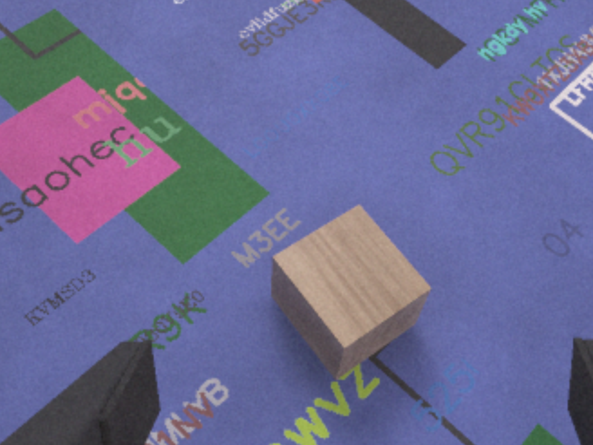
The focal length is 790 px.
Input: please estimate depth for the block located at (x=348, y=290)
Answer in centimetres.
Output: 28 cm.
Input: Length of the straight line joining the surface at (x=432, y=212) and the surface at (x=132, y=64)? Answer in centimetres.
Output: 15.4 cm.
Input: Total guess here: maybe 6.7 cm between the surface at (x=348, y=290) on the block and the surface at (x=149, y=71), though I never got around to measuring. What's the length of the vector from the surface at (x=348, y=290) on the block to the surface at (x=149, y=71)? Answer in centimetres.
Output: 15.5 cm.
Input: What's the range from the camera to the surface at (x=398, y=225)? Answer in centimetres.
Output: 33.4 cm.
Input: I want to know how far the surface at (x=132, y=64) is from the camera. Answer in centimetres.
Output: 37.1 cm.
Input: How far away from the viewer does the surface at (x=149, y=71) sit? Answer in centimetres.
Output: 36.9 cm.
